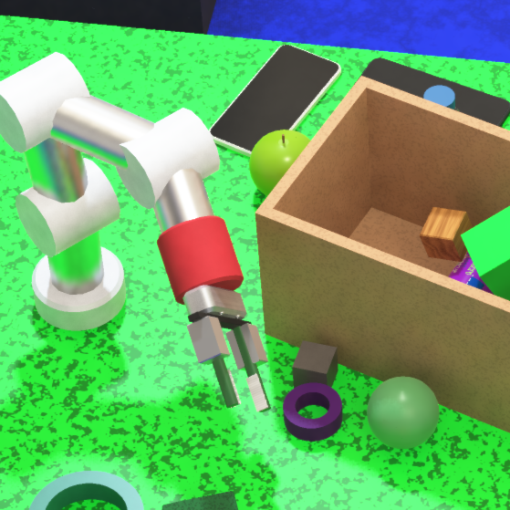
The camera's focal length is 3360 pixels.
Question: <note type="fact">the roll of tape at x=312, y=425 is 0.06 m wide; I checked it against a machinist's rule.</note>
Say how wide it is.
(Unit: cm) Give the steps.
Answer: Physical size = 6.0 cm (your figure)
Answer: 6.0 cm
